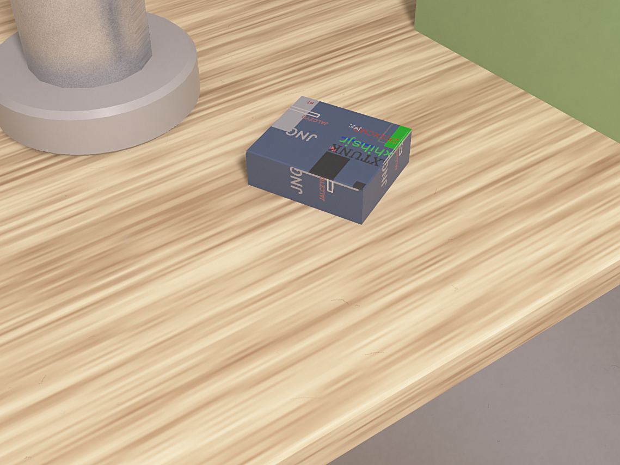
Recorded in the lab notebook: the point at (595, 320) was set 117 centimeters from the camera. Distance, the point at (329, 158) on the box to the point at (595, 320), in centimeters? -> 88.8
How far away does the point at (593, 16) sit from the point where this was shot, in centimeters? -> 41.2
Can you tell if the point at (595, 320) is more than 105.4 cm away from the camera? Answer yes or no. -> yes
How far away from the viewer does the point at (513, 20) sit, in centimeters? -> 45.5
